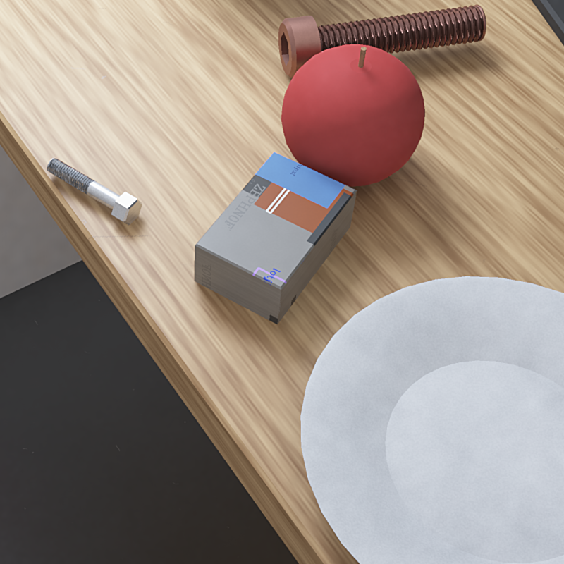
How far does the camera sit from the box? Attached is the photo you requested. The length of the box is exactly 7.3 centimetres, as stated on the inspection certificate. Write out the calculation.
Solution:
Real size = 7.3 cm (from the question)
Edge pixels: (226, 297), (319, 173)
Size in the image = sqrt((319 - 226)**2 + (297 - 173)**2) = 155 px
Focal length ~ 1090 px
Depth = focal length * real size / size in the image = 1090 * 7.3 / 155 = 51.3 cm
